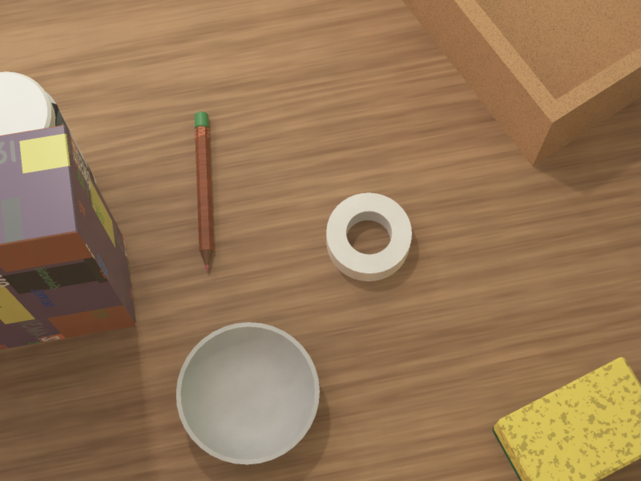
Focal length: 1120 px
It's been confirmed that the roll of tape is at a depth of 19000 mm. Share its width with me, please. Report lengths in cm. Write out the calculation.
19000 mm can't be right, so I'll go by the picture.
Distance from the camera ≈ 77.6 cm
Edges: (326, 237), (410, 237)
Apparent size = 410 - 326 = 84 px
Real size = distance from the camera * apparent size / focal length = 77.6 * 84 / 1120 = 5.8 cm
